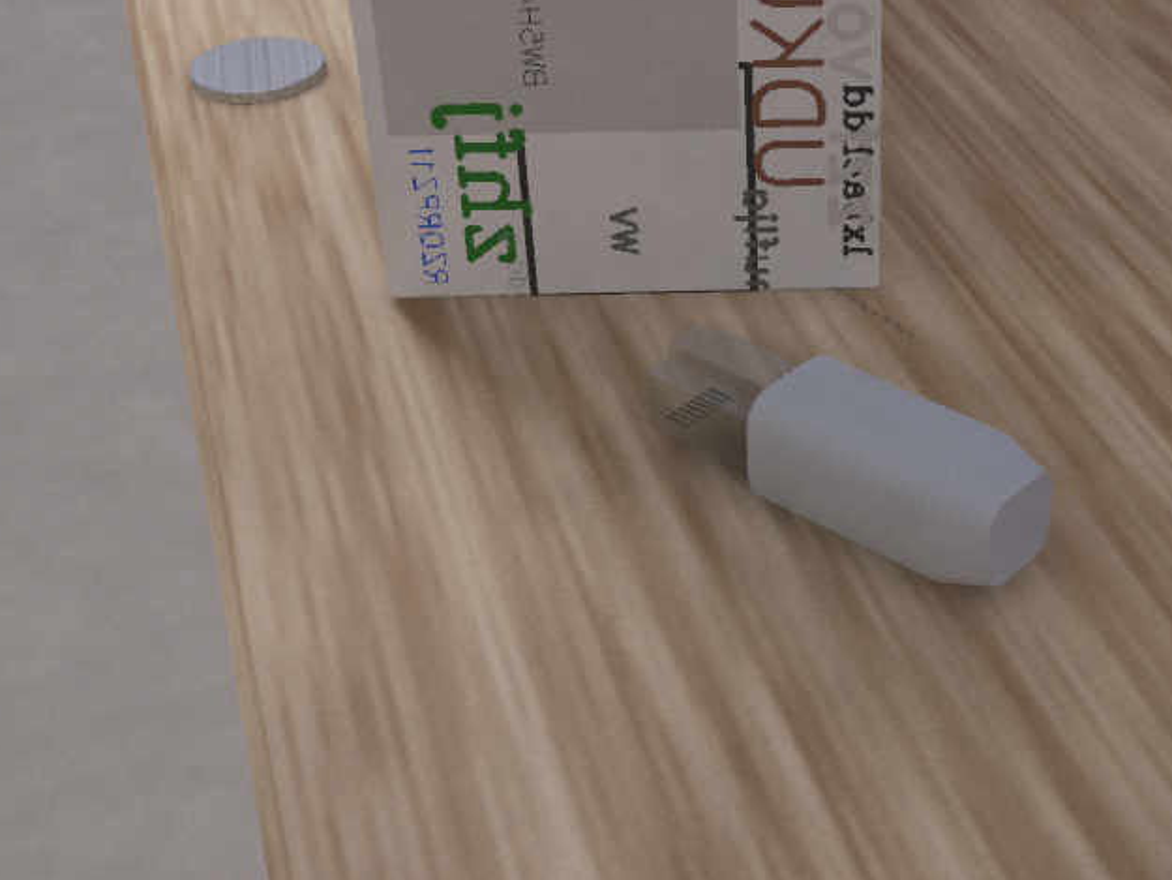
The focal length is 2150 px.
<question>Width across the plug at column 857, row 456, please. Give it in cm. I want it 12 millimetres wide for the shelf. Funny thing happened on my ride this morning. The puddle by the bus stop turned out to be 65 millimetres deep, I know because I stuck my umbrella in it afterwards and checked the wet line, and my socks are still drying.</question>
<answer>1.6 cm.</answer>
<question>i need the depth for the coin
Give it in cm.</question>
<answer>31.4 cm.</answer>
